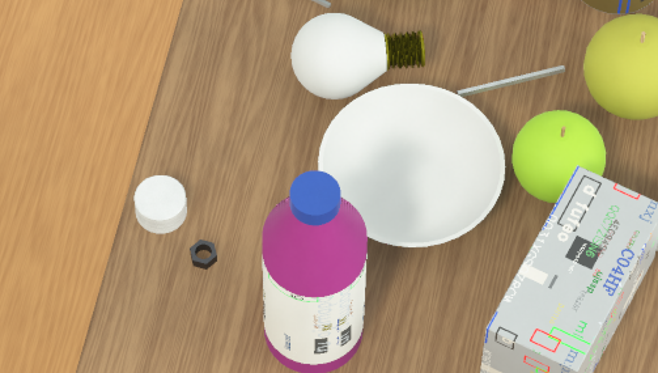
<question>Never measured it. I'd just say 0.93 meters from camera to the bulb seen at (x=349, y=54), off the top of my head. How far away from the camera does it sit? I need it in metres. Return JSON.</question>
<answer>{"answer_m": 1.9}</answer>
